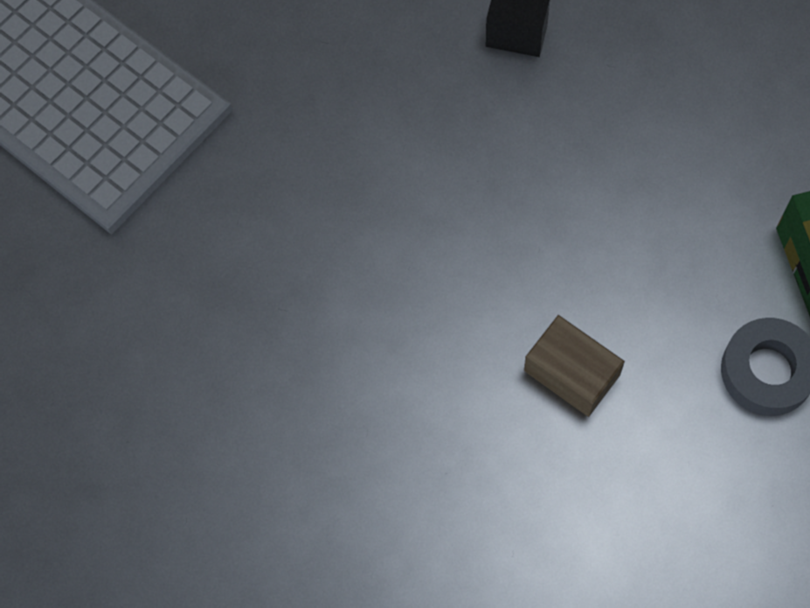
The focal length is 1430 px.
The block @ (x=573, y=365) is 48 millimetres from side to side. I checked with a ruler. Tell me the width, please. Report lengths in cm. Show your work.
Physical span = 4.8 cm (given)
Answer: 4.8 cm
